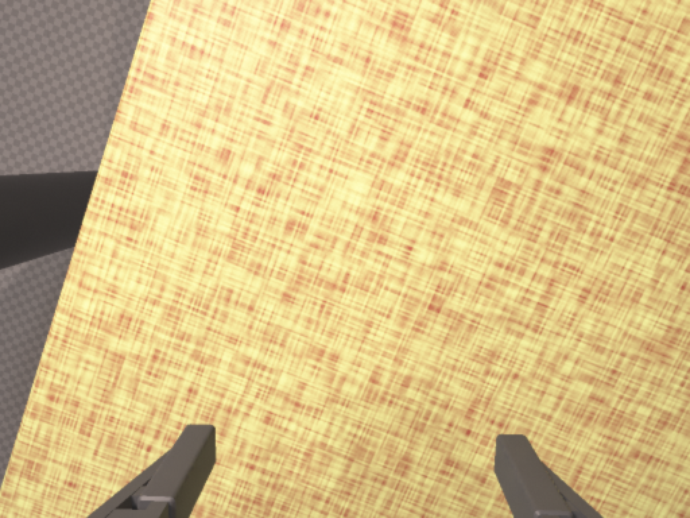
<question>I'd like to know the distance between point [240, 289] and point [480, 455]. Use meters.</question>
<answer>They're about 0.112 m apart.</answer>
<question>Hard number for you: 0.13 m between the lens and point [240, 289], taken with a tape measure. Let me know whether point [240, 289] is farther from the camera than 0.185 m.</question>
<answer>No.</answer>
